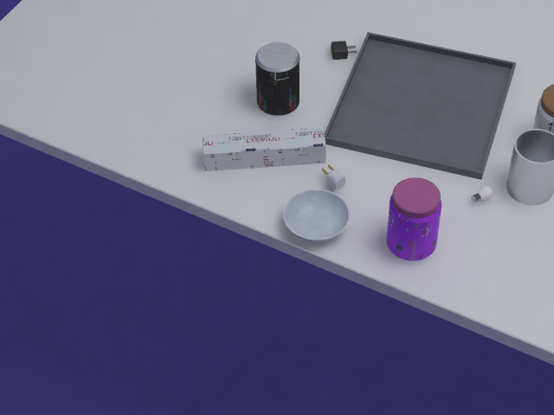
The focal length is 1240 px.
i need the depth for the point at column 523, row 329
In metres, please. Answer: ~1.84 metres
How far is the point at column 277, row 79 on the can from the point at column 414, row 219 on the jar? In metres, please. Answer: ~0.38 metres
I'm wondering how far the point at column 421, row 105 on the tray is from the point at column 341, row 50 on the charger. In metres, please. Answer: ~0.18 metres
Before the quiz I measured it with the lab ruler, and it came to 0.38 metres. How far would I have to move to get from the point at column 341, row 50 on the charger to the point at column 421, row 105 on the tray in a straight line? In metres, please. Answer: 0.38 metres
